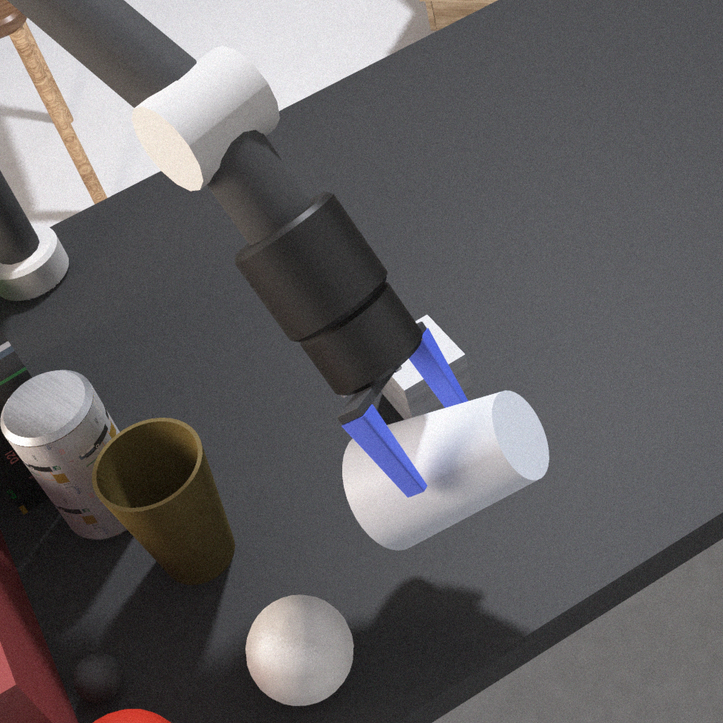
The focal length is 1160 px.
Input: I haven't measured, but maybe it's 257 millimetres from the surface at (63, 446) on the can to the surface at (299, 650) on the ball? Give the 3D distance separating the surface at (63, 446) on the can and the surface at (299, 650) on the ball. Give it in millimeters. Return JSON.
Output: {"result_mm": 214}
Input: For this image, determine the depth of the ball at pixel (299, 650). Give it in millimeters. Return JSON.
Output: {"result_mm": 688}
